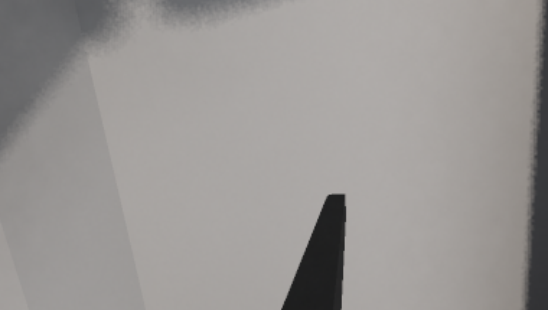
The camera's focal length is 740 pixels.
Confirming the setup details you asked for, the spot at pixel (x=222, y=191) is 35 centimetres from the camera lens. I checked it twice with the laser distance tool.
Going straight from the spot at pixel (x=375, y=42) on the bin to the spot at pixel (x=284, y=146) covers 6 centimetres.
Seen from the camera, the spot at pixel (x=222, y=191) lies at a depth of 35 centimetres.
